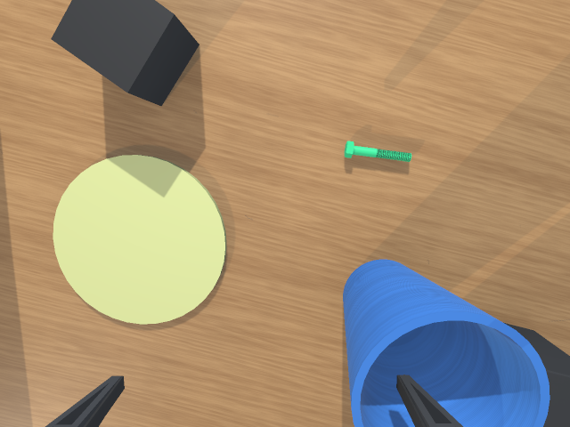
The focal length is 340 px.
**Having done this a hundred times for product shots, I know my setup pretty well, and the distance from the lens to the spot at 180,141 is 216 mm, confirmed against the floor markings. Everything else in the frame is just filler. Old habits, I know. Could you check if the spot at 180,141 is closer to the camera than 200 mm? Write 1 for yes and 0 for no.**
0

